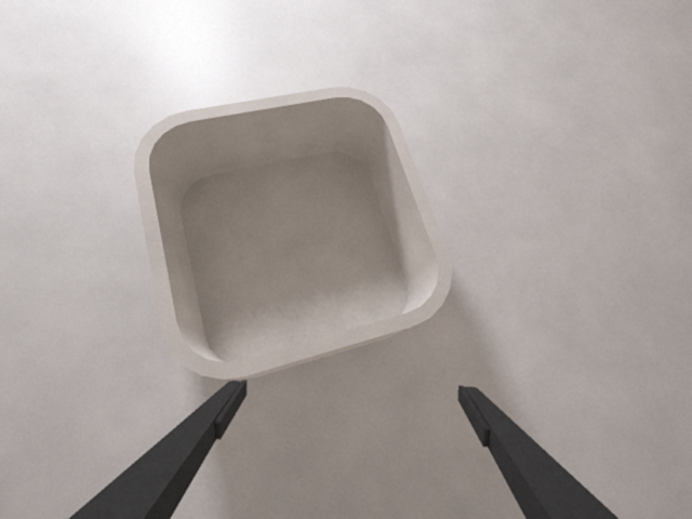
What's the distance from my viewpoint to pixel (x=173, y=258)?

221 millimeters

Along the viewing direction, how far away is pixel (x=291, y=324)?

263 millimeters

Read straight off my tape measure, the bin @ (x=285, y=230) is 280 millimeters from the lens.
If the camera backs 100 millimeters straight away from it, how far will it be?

380 millimeters

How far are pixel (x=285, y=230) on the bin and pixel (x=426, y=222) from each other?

105 millimeters

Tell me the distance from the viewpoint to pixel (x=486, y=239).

301 millimeters

